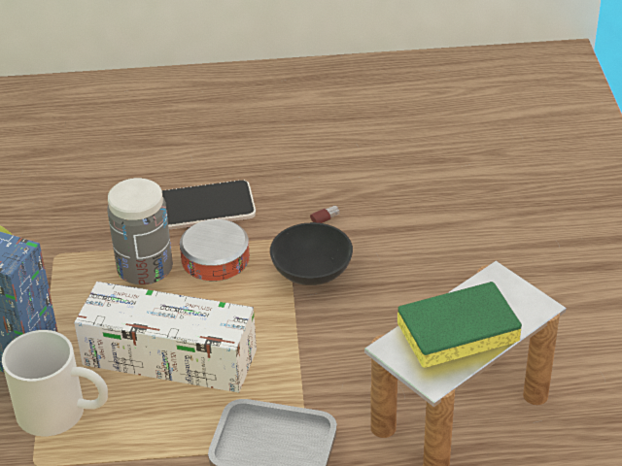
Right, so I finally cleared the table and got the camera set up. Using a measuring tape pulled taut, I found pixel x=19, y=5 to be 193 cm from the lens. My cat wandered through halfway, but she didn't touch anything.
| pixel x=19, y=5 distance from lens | 193 cm |
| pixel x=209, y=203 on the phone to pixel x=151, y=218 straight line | 18 cm |
